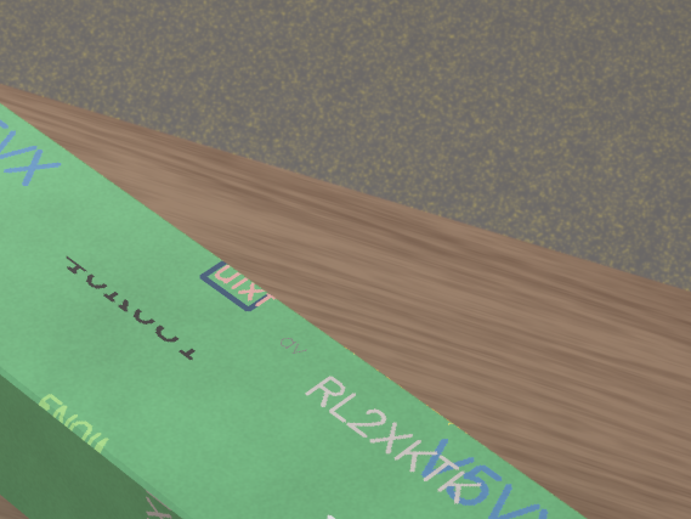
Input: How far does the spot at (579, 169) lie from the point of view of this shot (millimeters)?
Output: 1799 mm.
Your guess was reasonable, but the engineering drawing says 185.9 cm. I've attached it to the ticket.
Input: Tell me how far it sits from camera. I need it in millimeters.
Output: 1859 mm.
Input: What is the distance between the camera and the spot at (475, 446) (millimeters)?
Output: 453 mm.
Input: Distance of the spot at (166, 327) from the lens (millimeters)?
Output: 473 mm.
